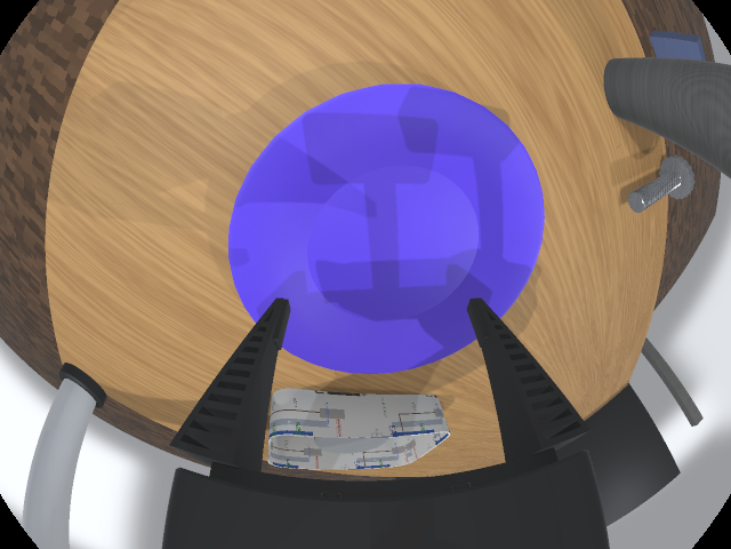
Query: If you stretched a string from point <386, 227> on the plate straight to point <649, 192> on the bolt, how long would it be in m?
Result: 0.24 m.
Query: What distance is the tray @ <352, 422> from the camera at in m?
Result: 0.23 m.
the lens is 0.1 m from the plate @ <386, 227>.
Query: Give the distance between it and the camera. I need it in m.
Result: 0.1 m.
